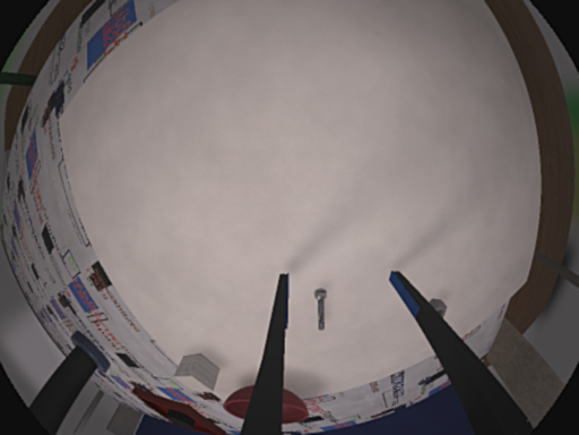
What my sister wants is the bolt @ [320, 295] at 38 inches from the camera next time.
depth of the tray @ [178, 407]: 7 inches
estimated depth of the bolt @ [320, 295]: 4 inches
